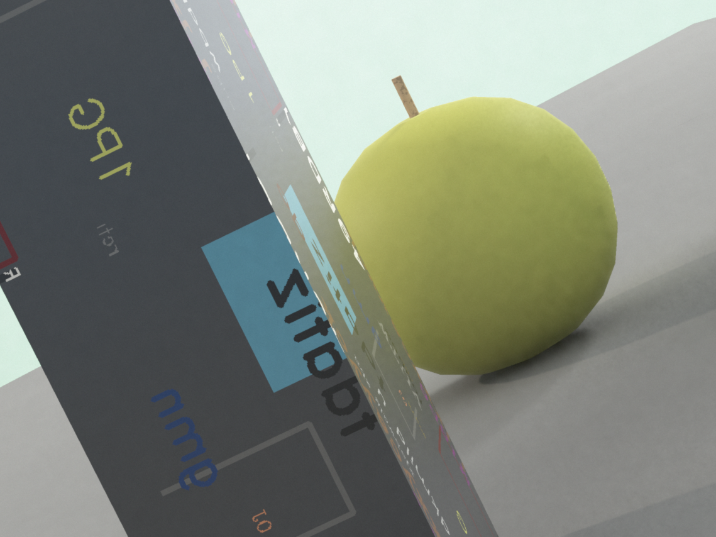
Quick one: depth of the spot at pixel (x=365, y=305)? 412 mm
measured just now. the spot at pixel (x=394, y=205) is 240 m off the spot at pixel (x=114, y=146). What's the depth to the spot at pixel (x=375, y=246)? 593 mm
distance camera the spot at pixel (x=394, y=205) 590 mm
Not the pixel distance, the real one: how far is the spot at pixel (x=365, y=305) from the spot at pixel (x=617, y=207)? 385 mm
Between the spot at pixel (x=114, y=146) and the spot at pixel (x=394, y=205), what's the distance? That 240 m doesn't fit this picture. I'd estimate 240 mm.
